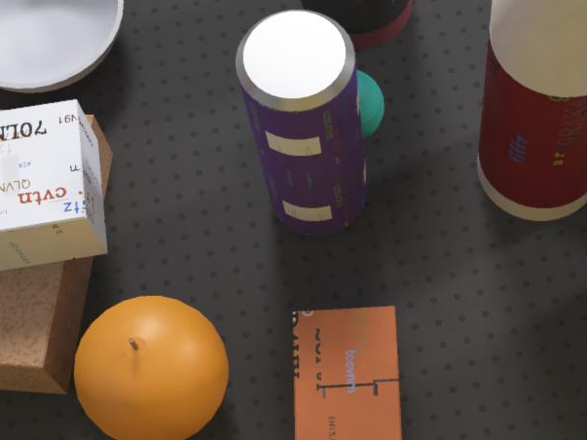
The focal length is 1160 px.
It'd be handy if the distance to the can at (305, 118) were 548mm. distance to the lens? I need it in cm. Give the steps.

Physical size ~ 5.1 cm
Opposite edges: (253, 135), (360, 109)
Size in the image = sqrt((360 - 253)**2 + (135 - 109)**2) = 110 px
Distance from the camera = focal length * physical size / size in the image = 1160 * 5.1 / 110 = 53.8 cm
